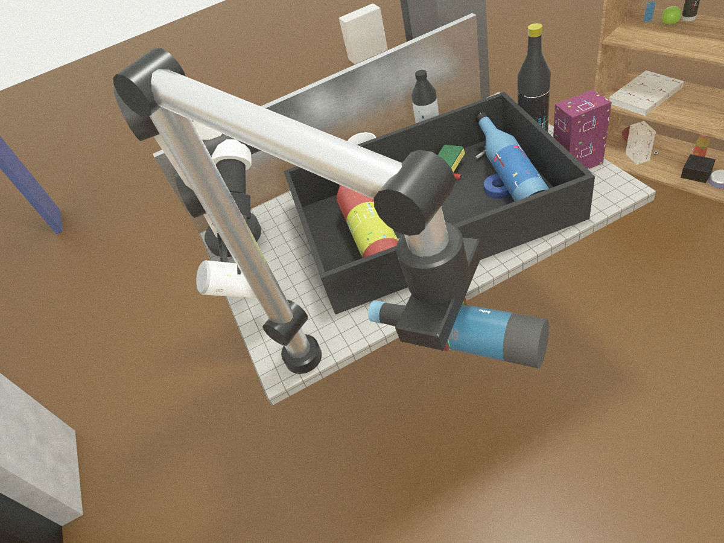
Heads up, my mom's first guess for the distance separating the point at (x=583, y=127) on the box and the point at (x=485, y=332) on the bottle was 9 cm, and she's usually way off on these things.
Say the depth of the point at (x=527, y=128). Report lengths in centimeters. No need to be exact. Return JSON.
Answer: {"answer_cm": 132}
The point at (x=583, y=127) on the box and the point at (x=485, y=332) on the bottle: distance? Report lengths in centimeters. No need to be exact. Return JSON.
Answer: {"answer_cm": 77}
